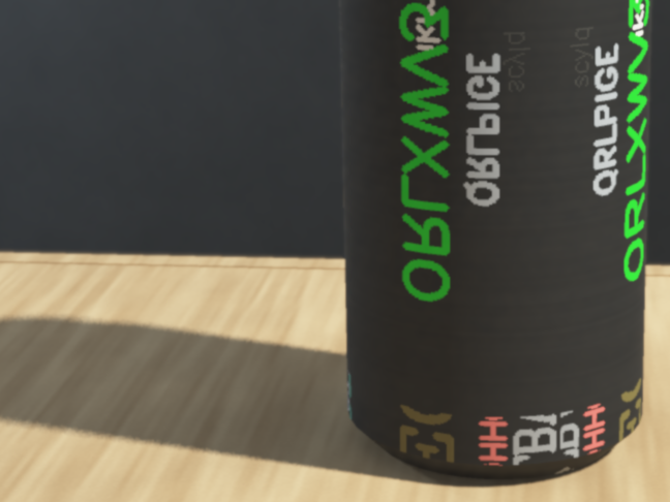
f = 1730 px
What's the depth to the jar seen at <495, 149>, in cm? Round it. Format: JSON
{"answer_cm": 36}
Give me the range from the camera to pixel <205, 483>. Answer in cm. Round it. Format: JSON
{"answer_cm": 39}
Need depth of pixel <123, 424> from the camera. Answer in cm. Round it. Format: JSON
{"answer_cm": 42}
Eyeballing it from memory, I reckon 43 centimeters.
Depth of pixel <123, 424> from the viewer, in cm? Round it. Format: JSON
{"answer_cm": 42}
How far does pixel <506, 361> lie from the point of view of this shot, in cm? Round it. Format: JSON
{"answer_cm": 37}
